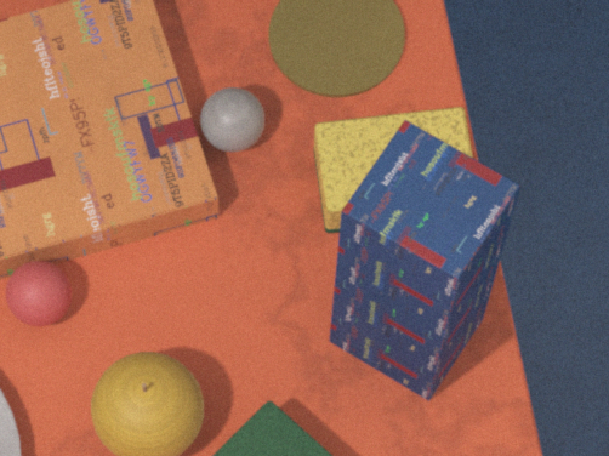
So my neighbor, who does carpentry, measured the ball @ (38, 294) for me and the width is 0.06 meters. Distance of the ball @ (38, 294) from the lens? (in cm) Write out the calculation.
Physical size = 6.0 cm, as given
Edge pixels: (6, 293), (70, 293)
Size in the image = 70 - 6 = 64 px
Focal length ≈ 2040 px
Depth = focal length * physical size / size in the image = 2040 * 6.0 / 64 = 191.2 cm
